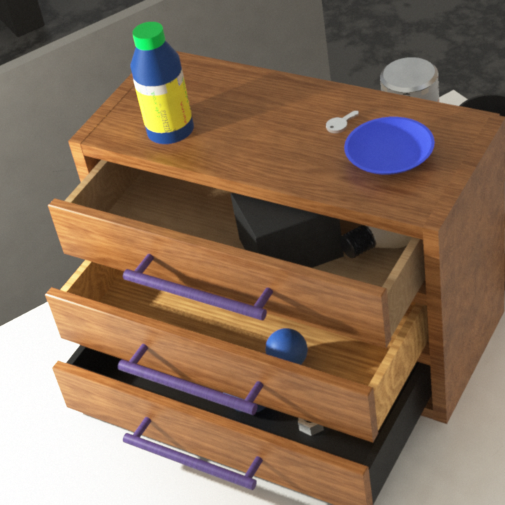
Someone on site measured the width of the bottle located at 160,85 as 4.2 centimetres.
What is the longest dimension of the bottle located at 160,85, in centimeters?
11
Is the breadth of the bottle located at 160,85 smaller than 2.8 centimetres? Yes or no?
No
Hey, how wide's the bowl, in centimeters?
7.4
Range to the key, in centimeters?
105.6
